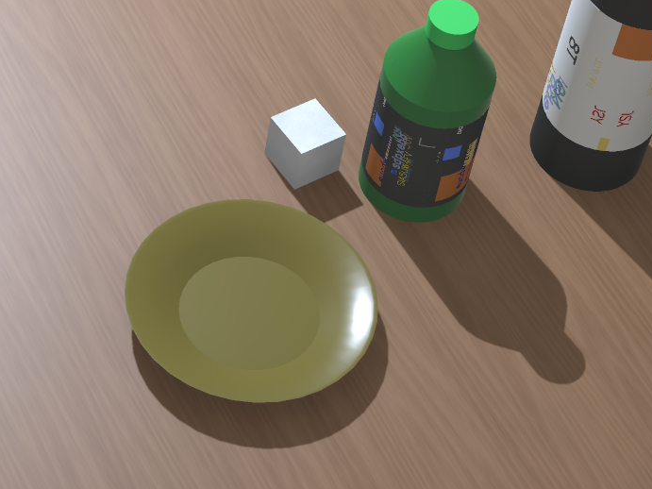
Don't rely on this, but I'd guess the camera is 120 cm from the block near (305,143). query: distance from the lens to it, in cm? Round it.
133
